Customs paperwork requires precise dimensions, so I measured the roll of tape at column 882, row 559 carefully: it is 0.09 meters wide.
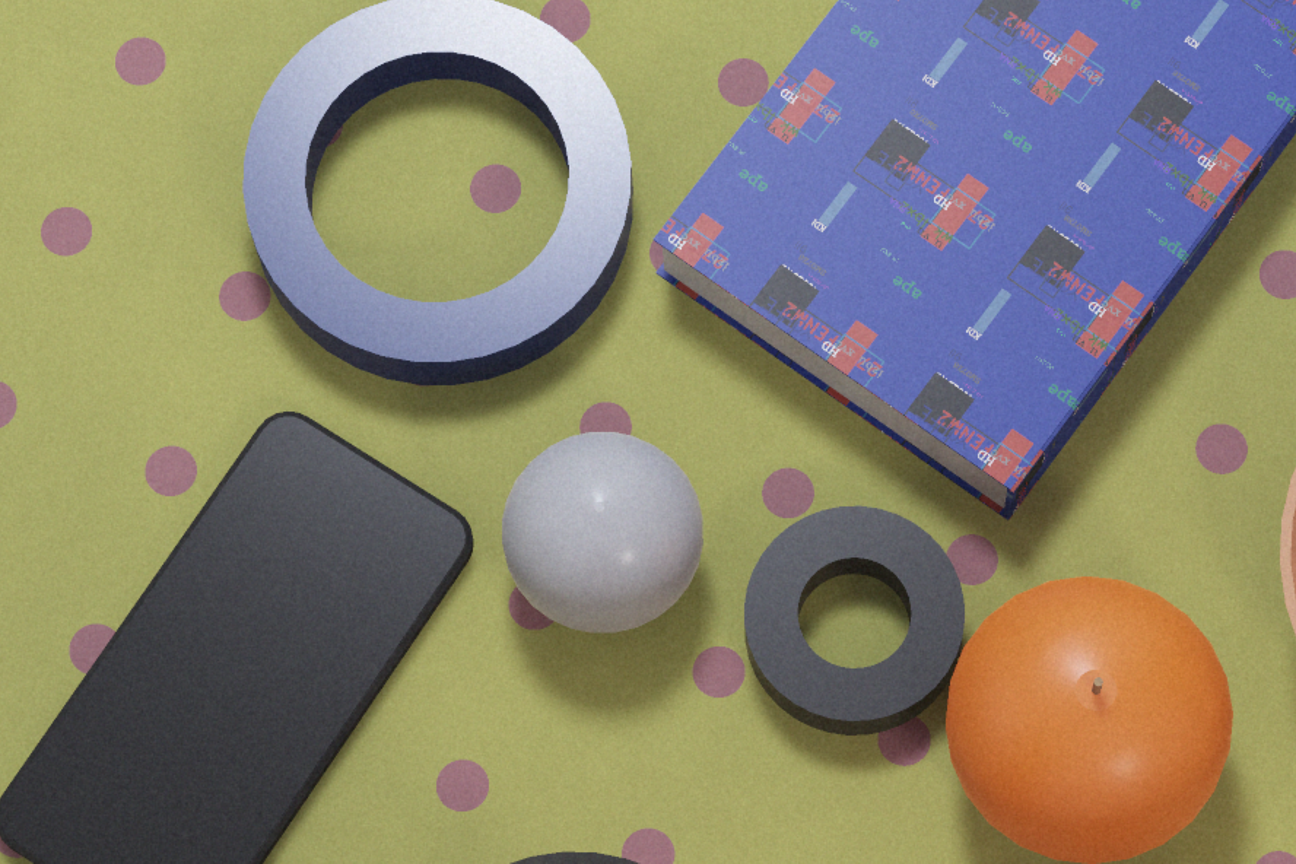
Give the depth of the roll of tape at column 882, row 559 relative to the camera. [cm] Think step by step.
Actual size ≈ 9.0 cm (given)
Edges: (745, 621), (963, 621)
Size in the image = 963 - 745 = 218 px
Focal length ≈ 5360 px
Depth = focal length × actual size / size in the image = 5360 × 9.0 / 218 = 221.3 cm
